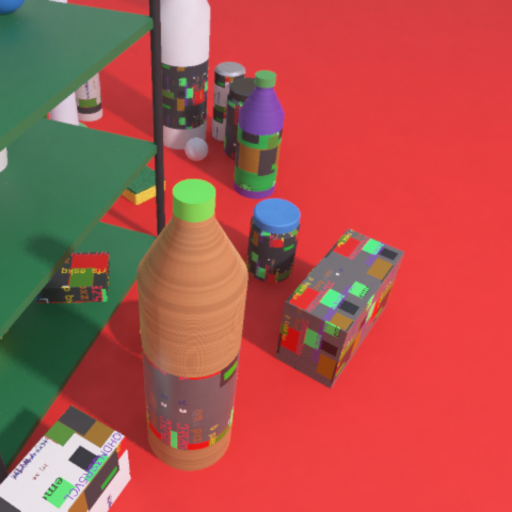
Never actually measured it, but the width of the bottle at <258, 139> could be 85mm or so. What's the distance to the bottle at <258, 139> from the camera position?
848mm

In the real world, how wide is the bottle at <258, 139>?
64mm

